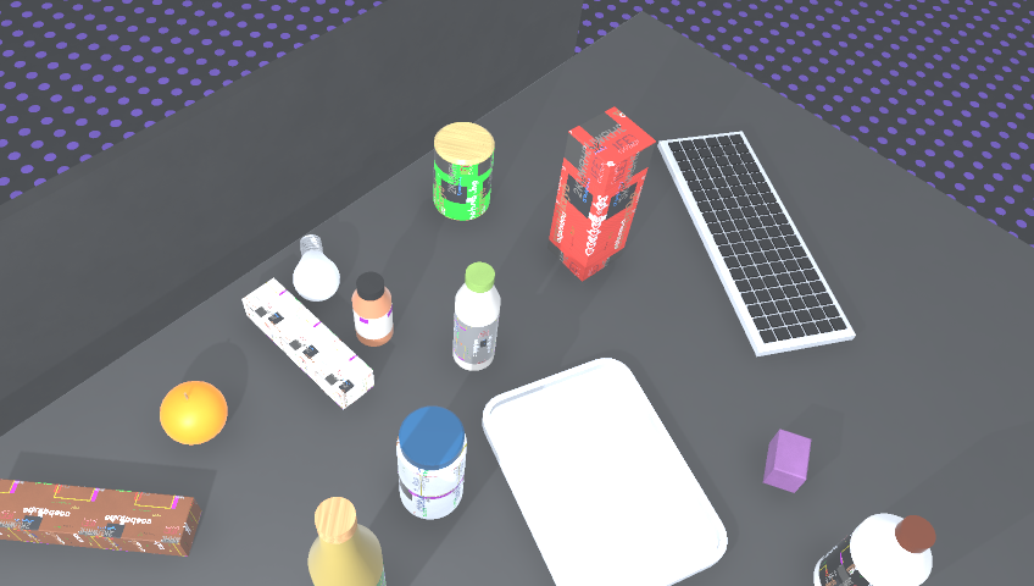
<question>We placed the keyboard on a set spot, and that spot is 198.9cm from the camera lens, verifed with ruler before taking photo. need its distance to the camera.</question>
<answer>198.9cm</answer>
